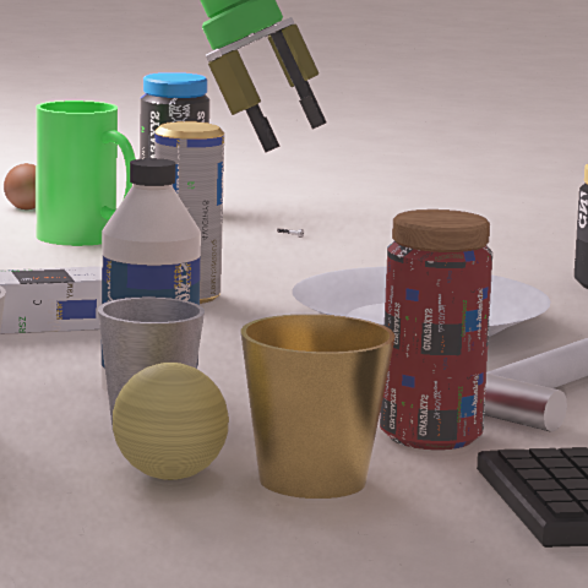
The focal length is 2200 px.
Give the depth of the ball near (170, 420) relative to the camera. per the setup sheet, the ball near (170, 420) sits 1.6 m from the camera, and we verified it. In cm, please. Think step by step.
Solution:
Depth = 160.0 cm (as stated)
No estimate is needed, so the answer is 160.0 cm.
